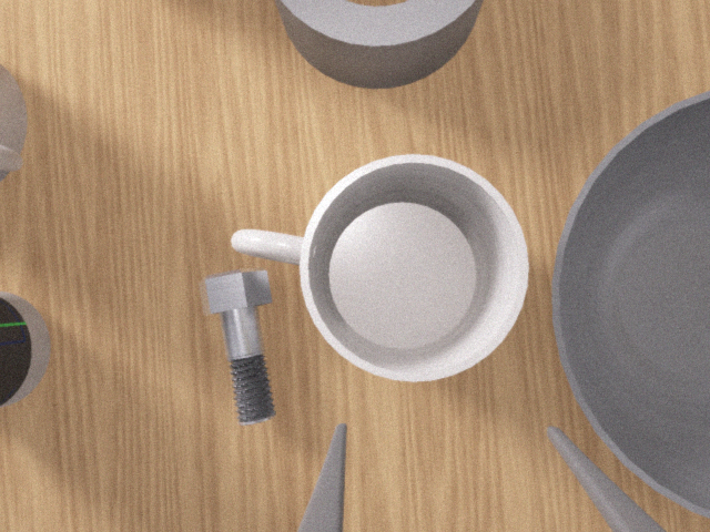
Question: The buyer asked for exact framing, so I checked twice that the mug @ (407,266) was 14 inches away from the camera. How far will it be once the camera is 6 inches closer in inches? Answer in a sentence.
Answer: It works out to 8 inches.

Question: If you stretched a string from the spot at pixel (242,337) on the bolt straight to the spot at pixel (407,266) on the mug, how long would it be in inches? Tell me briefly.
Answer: Straight line: 4.9 inches.

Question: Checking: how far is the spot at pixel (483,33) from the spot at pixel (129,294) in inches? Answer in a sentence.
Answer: I get 12.7 inches.

